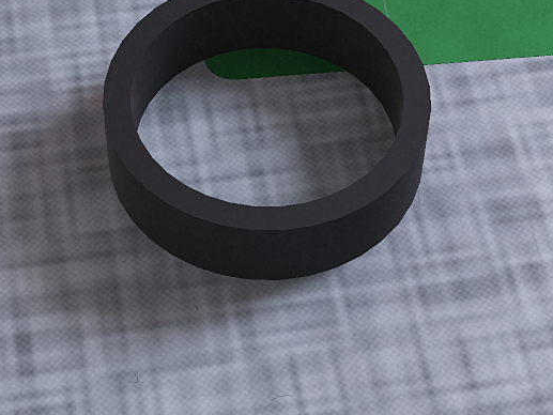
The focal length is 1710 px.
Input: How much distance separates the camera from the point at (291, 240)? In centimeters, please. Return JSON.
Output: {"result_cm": 45.4}
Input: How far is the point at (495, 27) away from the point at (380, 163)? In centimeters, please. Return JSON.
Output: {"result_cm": 8.4}
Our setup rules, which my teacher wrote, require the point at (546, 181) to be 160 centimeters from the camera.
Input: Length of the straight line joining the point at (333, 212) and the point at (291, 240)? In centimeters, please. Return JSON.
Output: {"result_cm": 1.3}
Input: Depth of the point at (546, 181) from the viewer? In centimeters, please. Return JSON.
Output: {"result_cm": 49.1}
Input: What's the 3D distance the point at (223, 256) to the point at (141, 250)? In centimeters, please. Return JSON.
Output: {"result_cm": 2.6}
